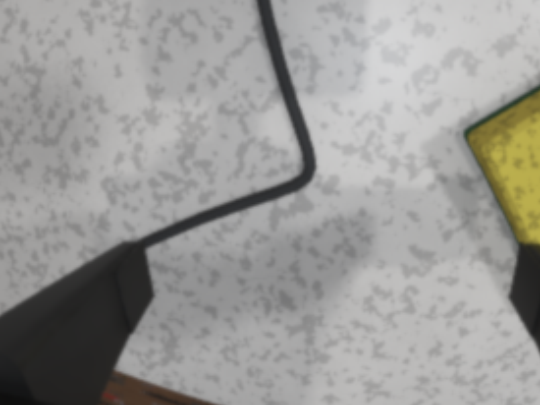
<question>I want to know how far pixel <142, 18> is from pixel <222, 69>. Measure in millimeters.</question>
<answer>37 mm</answer>
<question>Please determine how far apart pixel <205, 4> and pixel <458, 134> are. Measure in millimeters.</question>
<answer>102 mm</answer>
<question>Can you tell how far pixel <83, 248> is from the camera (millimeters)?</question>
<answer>198 mm</answer>
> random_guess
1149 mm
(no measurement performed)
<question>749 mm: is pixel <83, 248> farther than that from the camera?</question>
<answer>no</answer>
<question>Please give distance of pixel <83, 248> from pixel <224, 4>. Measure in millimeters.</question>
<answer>120 mm</answer>
